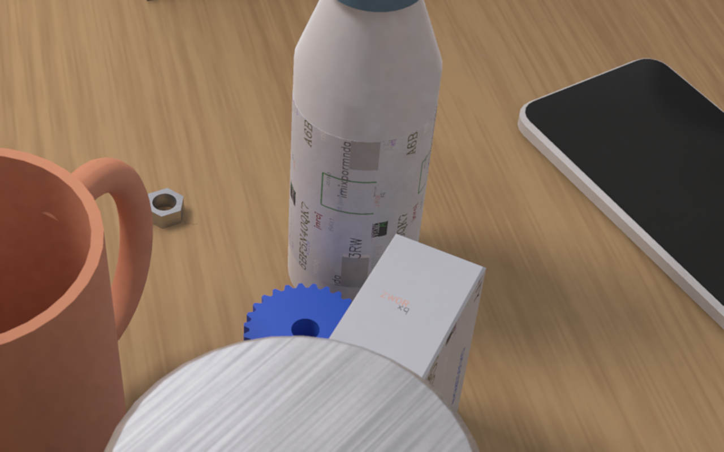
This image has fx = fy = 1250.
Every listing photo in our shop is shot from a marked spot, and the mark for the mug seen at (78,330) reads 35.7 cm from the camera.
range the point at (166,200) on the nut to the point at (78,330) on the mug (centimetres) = 19.9
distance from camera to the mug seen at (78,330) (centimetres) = 35.7
